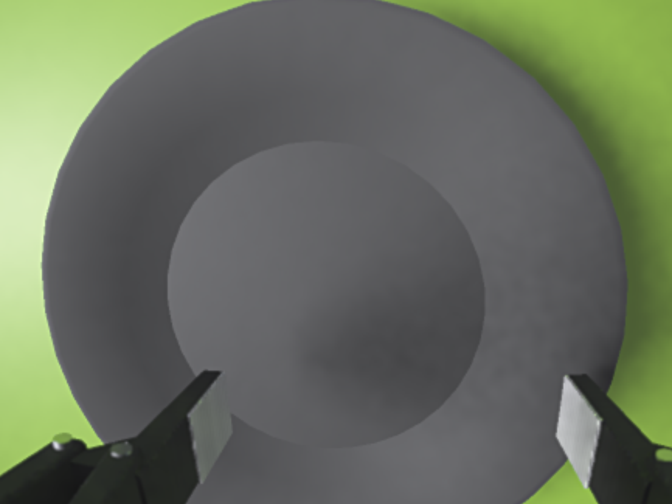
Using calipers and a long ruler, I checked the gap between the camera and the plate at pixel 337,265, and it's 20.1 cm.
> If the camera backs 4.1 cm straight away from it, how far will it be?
24.2 cm
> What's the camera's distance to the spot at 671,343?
approximately 19.4 cm
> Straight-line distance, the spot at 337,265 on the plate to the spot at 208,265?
approximately 5.4 cm
